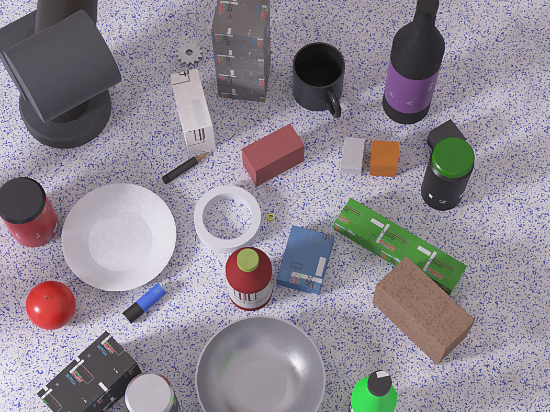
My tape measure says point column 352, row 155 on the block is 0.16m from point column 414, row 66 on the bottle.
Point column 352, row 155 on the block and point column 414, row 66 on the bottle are 0.16m apart.
